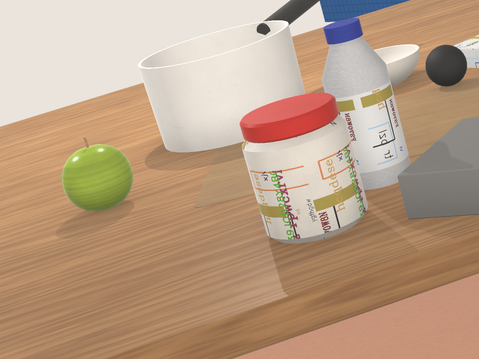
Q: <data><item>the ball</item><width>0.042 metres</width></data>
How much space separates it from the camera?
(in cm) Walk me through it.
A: True size: about 4.2 cm (as stated)
Edge pixels: (431, 51), (460, 79)
Apparent size = sqrt((460 - 431)^2 + (79 - 51)^2) = 40 px
Focal length: about 1230 px
Depth = focal length * true size / apparent size = 1230 * 4.2 / 40 = 129.2 cm
